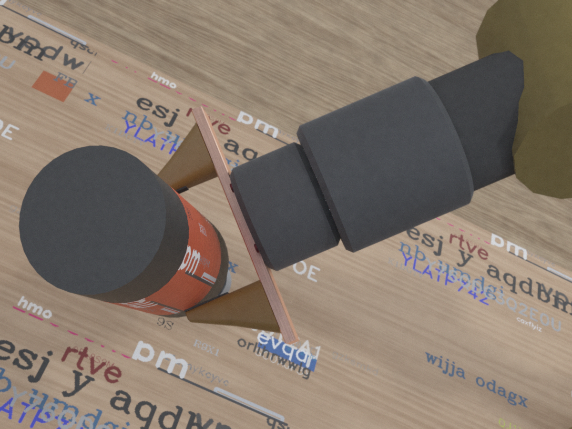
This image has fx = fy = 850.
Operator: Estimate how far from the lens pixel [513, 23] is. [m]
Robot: 0.432 m
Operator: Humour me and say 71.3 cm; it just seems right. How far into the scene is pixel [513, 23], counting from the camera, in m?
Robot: 0.432 m
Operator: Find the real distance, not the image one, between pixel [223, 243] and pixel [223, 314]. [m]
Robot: 0.046 m
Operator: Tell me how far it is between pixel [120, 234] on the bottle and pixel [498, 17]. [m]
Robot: 0.235 m
